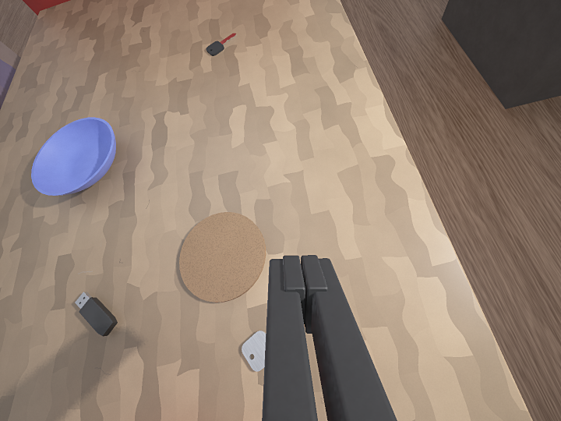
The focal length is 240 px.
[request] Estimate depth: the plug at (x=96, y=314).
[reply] roughly 22.5 centimetres
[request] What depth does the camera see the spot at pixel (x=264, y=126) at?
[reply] roughly 28.1 centimetres
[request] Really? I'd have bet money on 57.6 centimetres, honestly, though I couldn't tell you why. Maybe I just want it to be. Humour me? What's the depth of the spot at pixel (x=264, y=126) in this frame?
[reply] roughly 28.1 centimetres
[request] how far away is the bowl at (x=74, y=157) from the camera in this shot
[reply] roughly 31.4 centimetres
